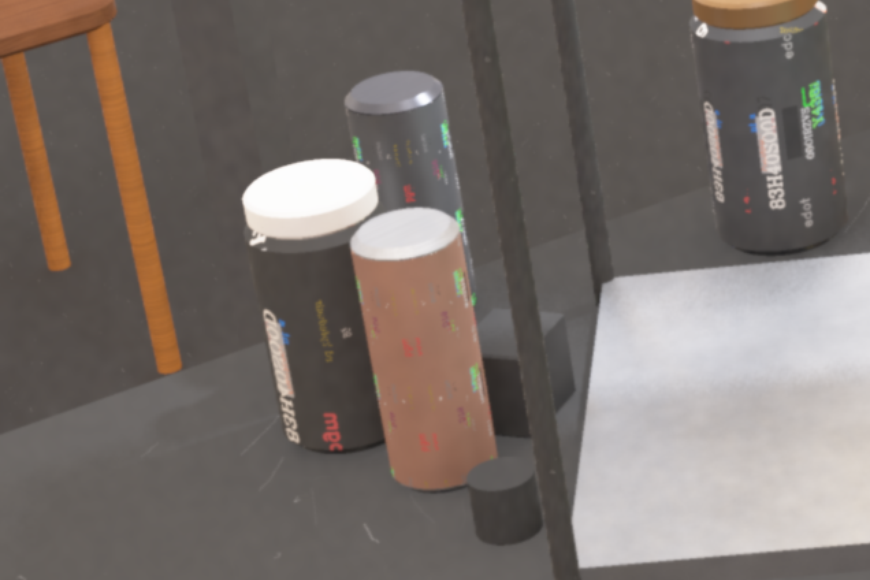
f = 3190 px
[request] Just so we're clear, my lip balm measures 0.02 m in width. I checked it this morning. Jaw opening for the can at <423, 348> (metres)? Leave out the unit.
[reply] 0.05
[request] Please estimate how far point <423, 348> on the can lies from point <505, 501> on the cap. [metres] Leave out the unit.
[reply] 0.09
